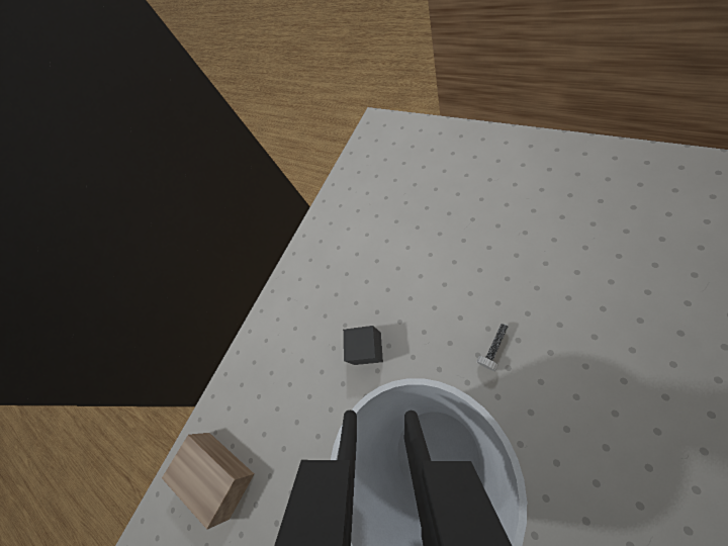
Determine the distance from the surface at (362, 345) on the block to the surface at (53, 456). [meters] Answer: 1.702 metres
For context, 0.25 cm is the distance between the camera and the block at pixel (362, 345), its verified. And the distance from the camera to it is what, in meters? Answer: I think there's been a mix-up: it looks like 0.25 metres, not 0.25 cm.
